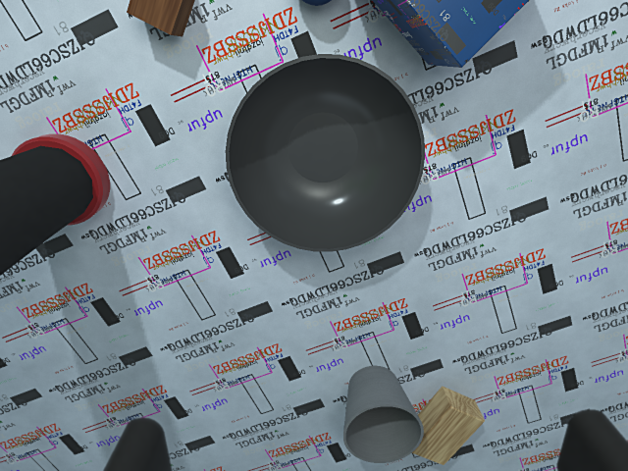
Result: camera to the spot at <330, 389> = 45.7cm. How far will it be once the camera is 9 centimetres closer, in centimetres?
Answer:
36.7 centimetres
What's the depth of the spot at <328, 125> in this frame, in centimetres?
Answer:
approximately 34.2 centimetres
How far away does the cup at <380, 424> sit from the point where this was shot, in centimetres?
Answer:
approximately 44.2 centimetres
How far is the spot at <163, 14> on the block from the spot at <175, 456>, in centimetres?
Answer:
approximately 46.5 centimetres
